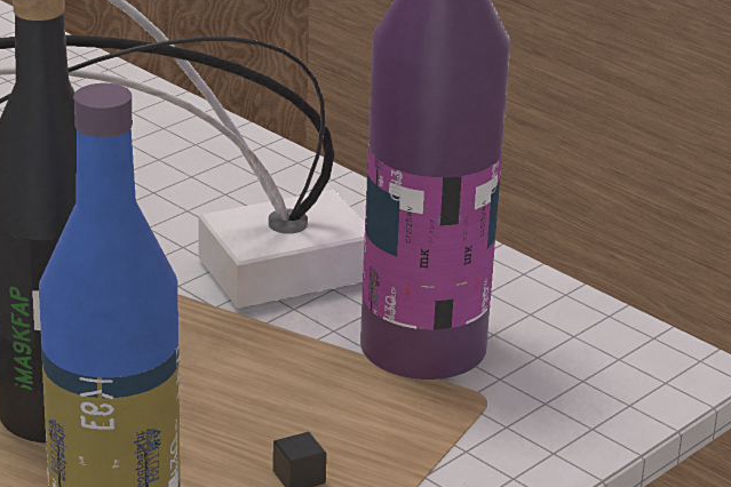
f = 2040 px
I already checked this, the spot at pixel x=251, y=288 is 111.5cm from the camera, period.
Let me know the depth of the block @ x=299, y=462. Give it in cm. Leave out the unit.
96.9
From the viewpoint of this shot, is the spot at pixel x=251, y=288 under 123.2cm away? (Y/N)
Y
